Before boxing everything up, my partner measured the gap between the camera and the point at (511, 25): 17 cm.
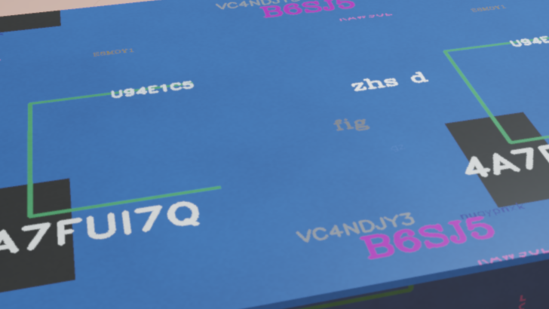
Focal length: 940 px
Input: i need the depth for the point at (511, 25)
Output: 17 cm
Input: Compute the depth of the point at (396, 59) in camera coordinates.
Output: approximately 16.1 cm
